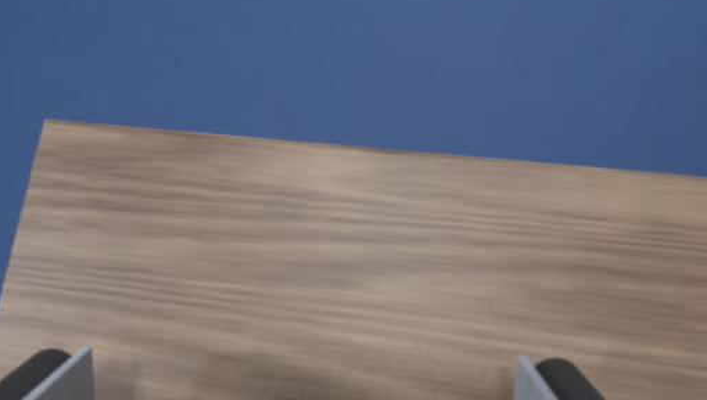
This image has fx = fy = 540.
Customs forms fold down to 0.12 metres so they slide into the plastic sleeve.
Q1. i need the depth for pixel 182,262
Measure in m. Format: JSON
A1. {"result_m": 0.151}

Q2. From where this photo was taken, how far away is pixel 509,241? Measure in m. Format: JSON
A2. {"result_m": 0.147}

